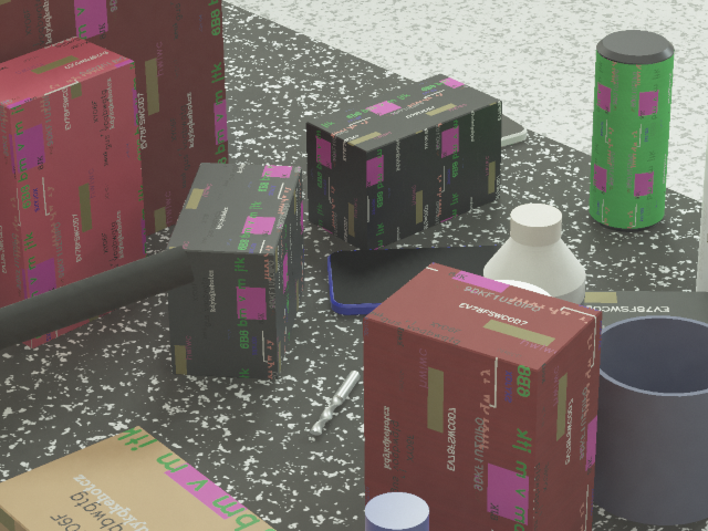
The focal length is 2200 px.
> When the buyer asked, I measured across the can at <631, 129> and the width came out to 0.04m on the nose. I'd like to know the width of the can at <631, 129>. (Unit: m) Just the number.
0.04
